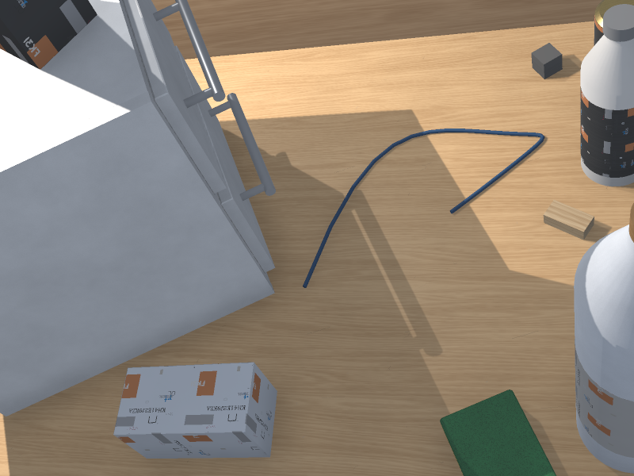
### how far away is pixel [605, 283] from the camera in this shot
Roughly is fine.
46 centimeters

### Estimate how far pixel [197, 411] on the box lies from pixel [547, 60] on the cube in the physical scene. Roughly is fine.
52 centimeters

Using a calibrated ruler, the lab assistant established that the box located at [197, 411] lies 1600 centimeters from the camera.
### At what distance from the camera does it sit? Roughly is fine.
About 70 centimeters, going by the photo. Is 1600 centimeters a typo?

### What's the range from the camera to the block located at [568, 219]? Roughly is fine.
77 centimeters

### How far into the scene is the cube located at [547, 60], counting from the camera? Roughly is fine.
87 centimeters

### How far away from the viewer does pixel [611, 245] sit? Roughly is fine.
46 centimeters

